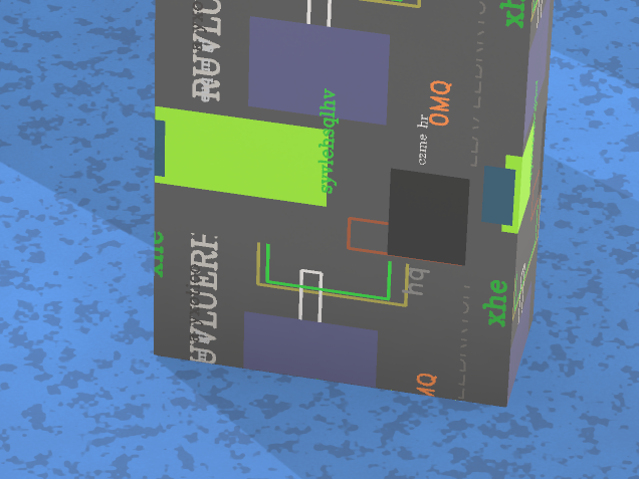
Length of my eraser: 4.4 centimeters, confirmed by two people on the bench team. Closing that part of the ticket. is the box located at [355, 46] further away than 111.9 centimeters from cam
Nope
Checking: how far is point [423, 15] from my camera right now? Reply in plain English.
Maybe 94.5 centimeters.
